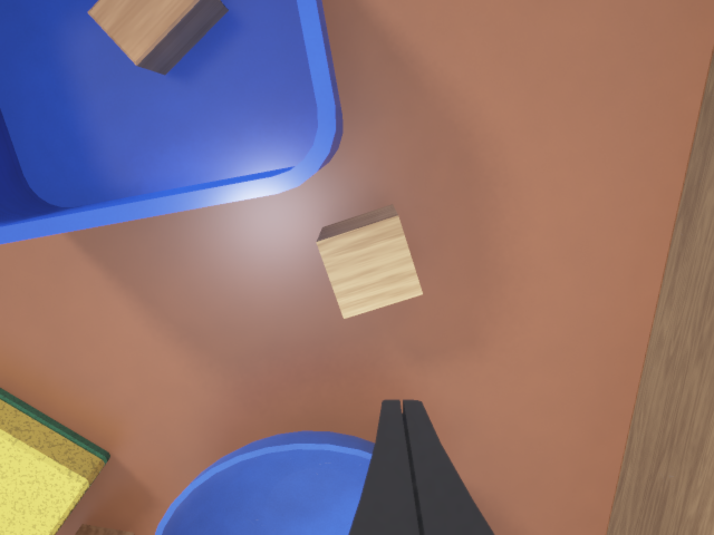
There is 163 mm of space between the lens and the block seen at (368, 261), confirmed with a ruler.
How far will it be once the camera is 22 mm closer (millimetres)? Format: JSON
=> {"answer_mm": 141}
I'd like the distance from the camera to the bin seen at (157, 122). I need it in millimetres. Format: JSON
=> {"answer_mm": 177}
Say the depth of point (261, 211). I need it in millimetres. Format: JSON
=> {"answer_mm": 187}
